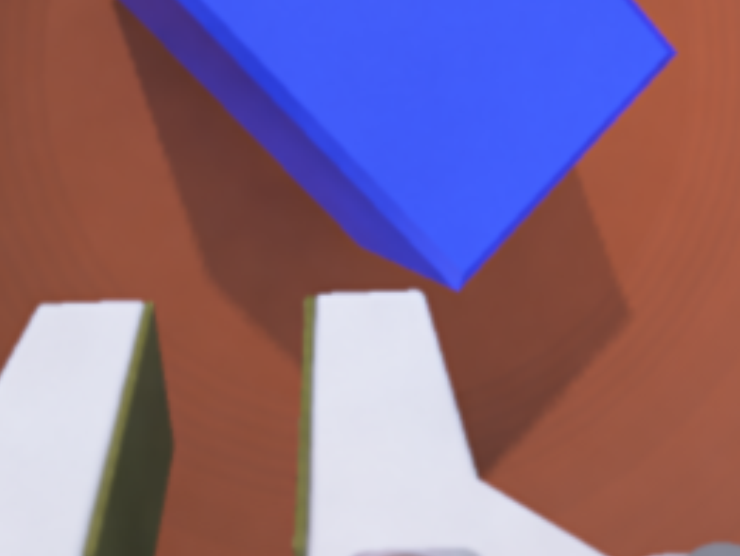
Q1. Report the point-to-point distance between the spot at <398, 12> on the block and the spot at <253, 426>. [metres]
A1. It's about 0.051 meters.

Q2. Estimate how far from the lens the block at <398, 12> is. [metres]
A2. 0.095 meters.

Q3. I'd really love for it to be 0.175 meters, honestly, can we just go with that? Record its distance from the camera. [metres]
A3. It's 0.095 meters away.

